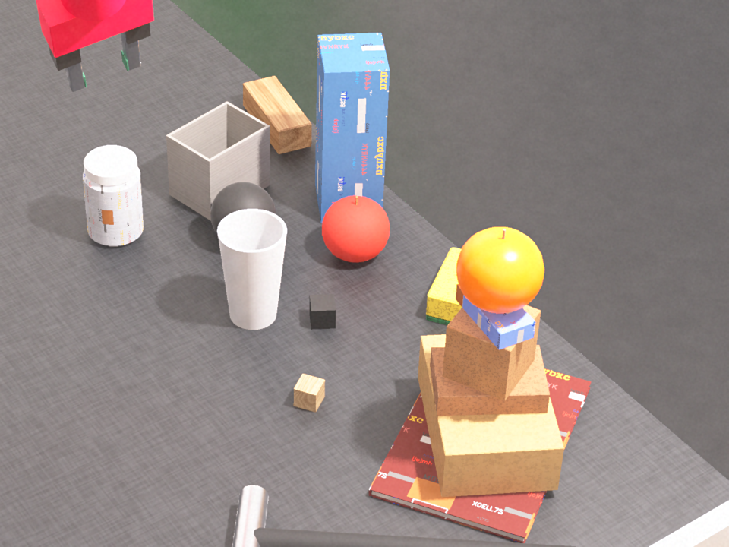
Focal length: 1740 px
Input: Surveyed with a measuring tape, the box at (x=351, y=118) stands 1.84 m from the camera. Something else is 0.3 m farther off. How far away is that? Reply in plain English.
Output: That would be 2.14 m.
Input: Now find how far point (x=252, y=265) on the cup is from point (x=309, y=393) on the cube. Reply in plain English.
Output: Straight line: 0.14 m.
